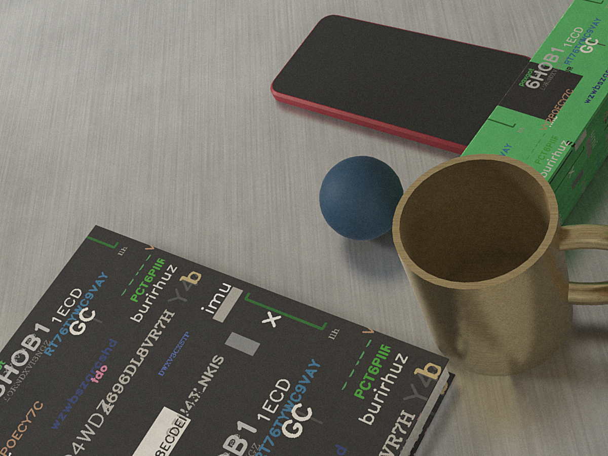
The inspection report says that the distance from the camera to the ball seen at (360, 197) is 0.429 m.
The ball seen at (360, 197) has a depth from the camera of 0.429 m.
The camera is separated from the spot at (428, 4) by 0.548 m.
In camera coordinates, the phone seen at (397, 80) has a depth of 0.507 m.
